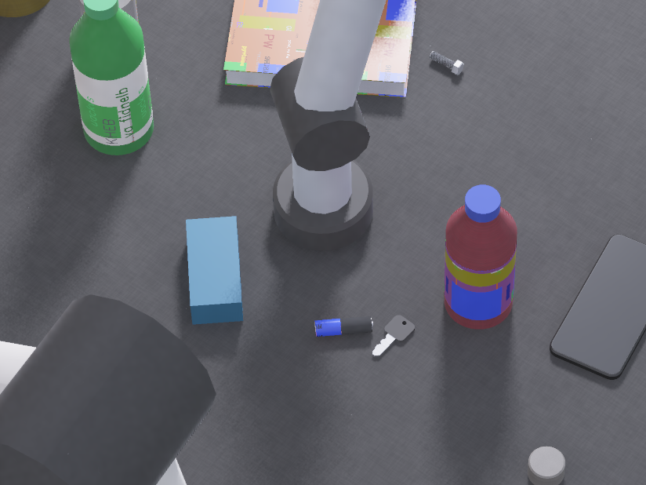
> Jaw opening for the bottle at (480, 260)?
~0.06 m.
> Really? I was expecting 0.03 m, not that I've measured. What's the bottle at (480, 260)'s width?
~0.06 m.
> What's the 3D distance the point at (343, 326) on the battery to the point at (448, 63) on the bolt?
~0.31 m.
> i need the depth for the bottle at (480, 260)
~2.36 m.
